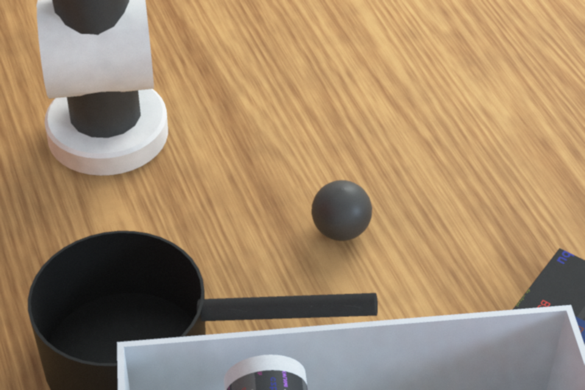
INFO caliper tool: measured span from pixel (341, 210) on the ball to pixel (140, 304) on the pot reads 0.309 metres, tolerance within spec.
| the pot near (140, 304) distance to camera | 1.77 metres. |
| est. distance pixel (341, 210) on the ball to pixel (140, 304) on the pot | 0.309 metres. |
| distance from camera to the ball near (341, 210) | 1.802 metres. |
